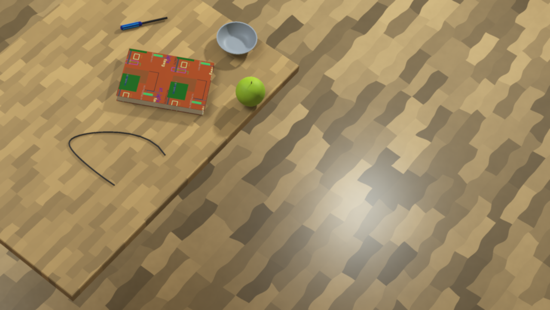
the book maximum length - 0.8 feet
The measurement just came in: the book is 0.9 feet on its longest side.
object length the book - 0.9 feet
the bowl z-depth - 11.5 feet
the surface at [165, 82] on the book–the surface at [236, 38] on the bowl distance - 1 foot
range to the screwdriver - 11.4 feet
